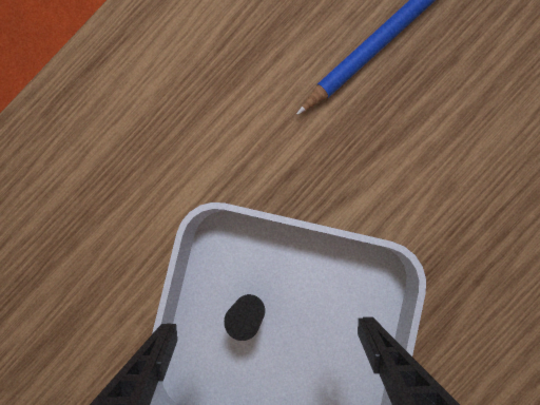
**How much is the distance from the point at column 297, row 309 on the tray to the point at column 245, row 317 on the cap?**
4 cm

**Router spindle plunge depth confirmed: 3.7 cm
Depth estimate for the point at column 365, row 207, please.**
23.6 cm

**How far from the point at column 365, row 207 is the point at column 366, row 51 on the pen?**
9.1 cm

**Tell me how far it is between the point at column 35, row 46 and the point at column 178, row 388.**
97.2 cm

